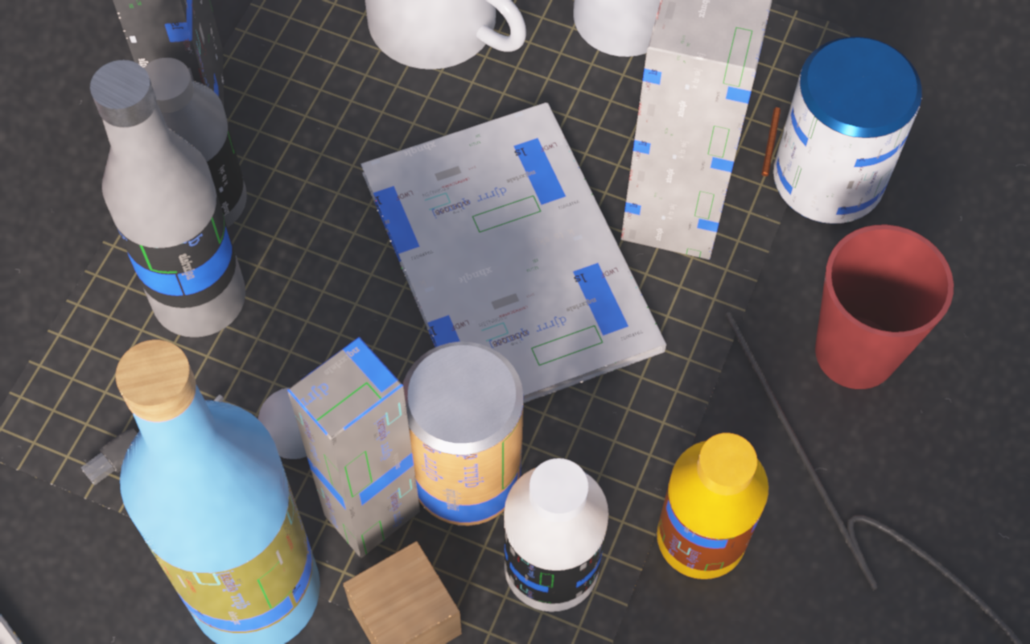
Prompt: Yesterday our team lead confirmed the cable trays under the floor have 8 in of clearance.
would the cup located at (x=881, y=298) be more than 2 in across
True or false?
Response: true

